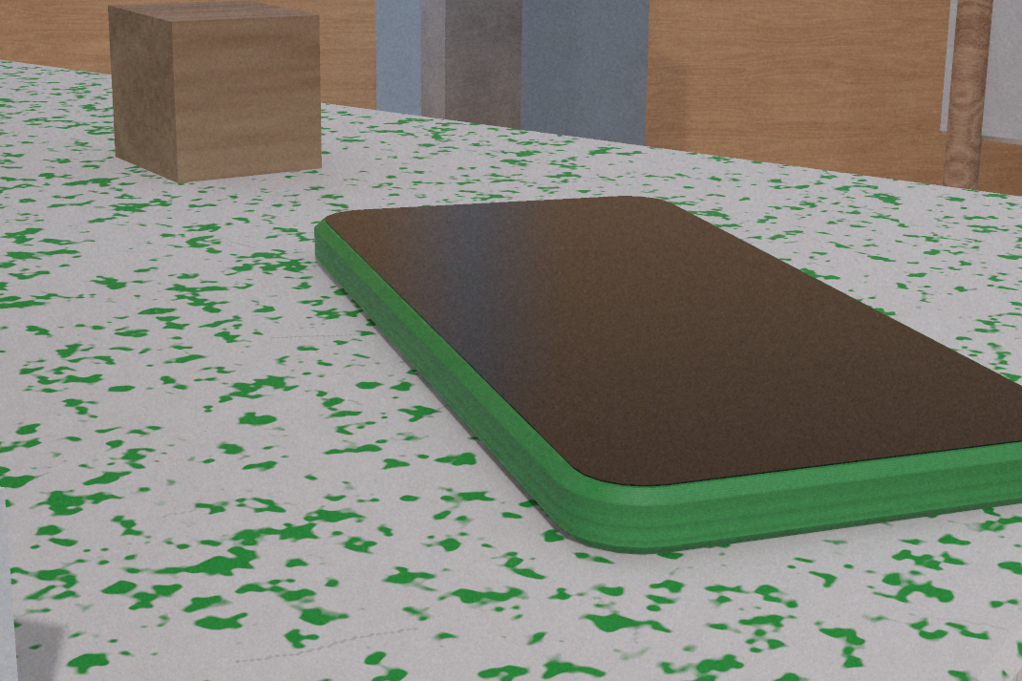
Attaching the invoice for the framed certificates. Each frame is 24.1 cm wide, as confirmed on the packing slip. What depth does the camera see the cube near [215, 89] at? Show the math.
Physical size ≈ 4.9 cm
Edge pixels: (113, 95), (320, 87)
Apparent size = √((320 - 113)² + (95 - 87)²) = 207 px
Focal length ≈ 1700 px
Distance = focal length × physical size / apparent size = 1700 × 4.9 / 207 = 40.2 cm
